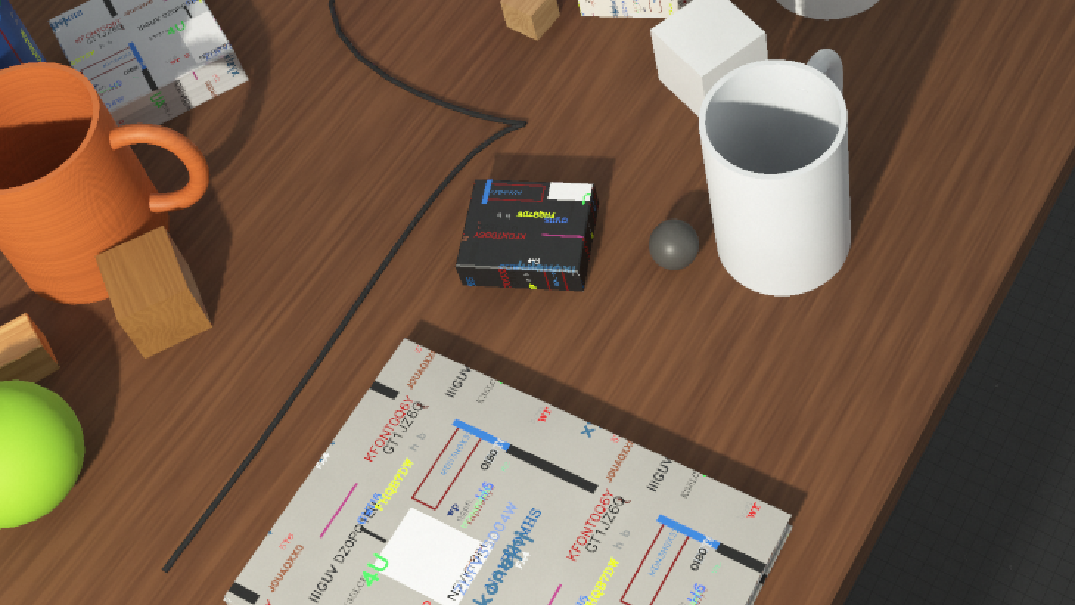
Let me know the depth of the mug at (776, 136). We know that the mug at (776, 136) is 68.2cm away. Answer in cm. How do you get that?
Distance from the camera ≈ 68.2 cm, as given
No estimate is needed, so the answer is 68.2 cm.
